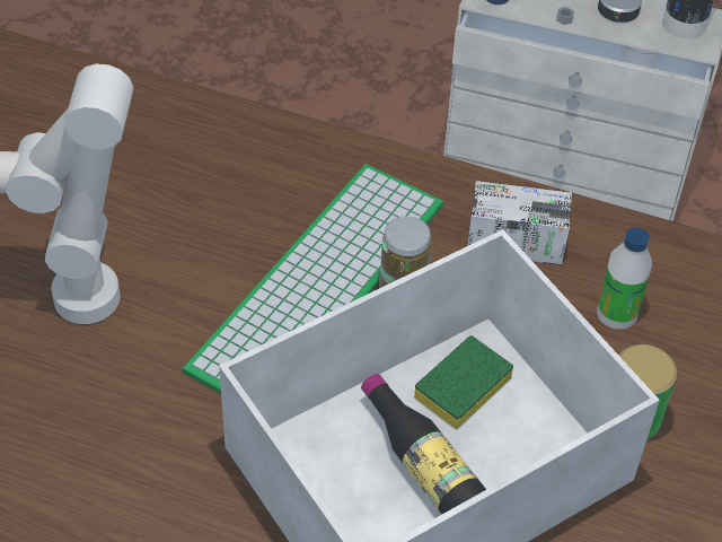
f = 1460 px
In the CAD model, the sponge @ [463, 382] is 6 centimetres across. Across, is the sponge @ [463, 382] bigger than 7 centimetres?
no
